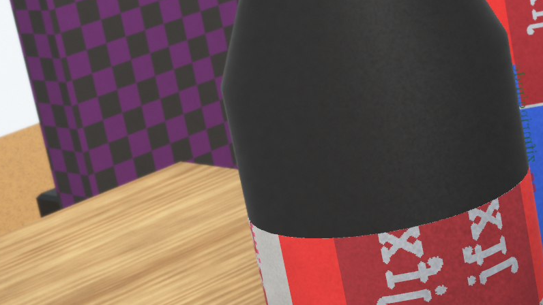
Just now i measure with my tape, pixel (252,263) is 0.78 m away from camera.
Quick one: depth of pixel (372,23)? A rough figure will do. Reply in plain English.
The camera is 0.36 m from pixel (372,23).
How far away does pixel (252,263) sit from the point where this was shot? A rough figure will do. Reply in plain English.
It's 0.78 m away.
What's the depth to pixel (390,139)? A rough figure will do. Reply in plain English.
It's 0.36 m away.
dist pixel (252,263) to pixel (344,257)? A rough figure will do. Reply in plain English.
I get 0.41 m.
